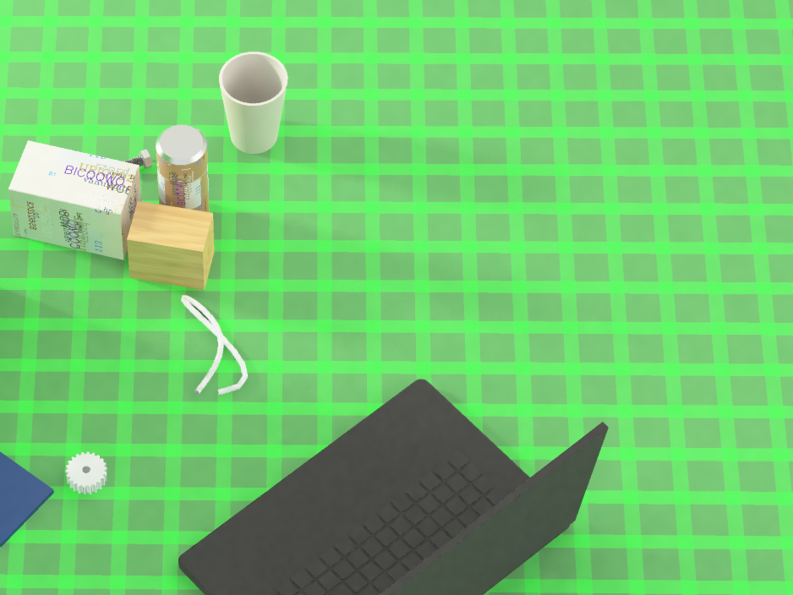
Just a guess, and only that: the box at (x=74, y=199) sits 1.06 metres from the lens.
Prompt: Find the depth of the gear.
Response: 3.18 metres

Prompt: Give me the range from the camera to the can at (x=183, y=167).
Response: 3.25 metres

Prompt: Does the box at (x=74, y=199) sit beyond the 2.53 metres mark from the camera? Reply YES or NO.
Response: YES

